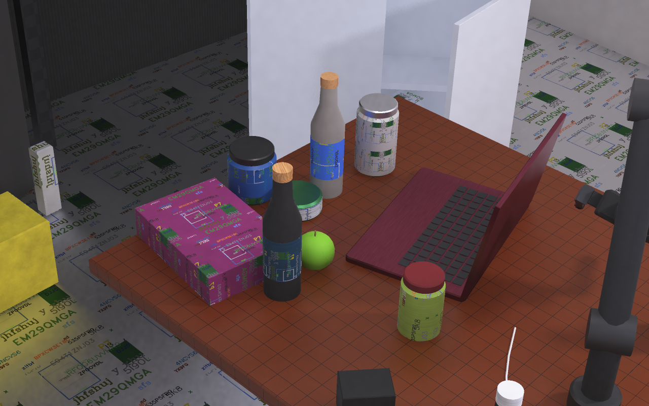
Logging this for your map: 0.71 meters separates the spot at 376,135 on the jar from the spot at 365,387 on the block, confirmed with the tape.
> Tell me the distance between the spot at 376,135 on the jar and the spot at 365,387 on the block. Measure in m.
0.71 meters
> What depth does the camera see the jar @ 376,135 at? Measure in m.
approximately 2.24 meters
